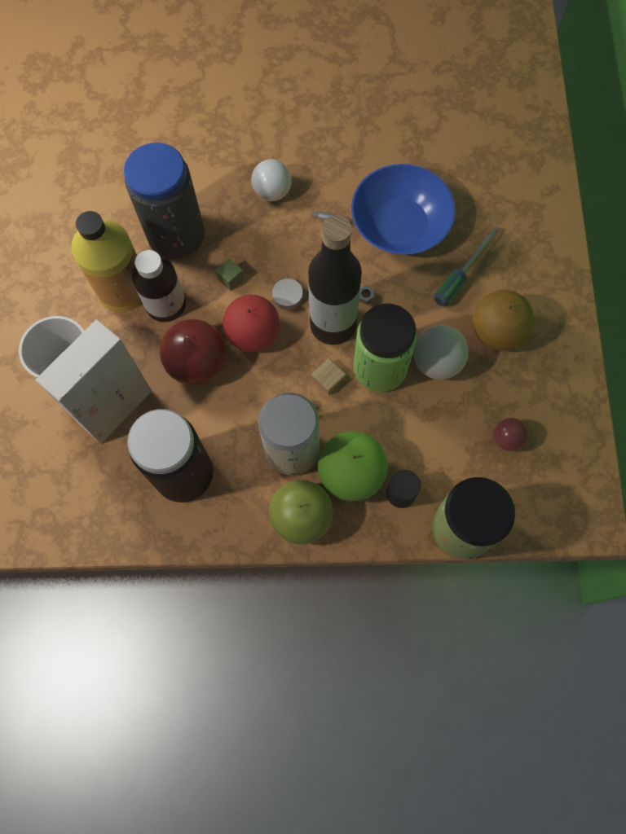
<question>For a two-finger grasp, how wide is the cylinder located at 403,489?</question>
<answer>3.4 cm</answer>
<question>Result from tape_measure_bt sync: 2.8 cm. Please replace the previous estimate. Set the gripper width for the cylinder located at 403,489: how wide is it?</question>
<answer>2.8 cm</answer>
